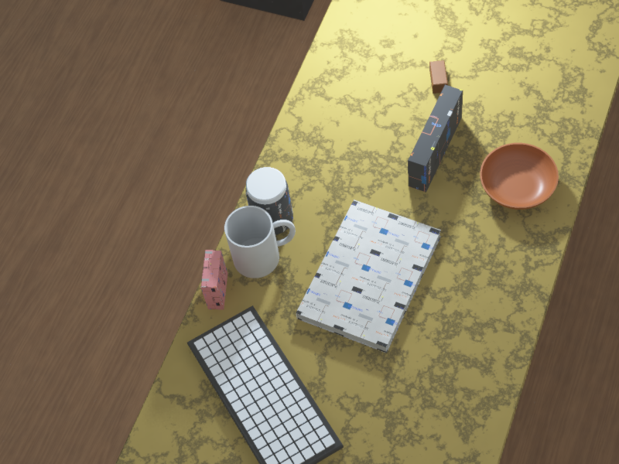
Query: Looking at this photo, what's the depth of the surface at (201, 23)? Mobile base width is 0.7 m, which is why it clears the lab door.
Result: Around 3.47 m
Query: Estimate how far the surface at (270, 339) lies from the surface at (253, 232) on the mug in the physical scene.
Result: Around 0.21 m
